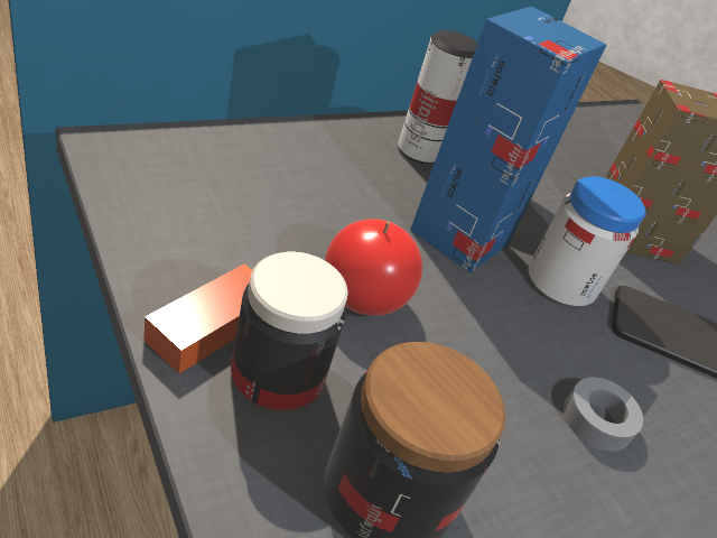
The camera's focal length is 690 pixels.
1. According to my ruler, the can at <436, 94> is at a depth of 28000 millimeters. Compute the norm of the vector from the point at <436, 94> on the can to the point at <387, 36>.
362 millimeters
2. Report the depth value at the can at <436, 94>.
I think there's been a mix-up: it looks like 704 millimeters, not 28000 millimeters.
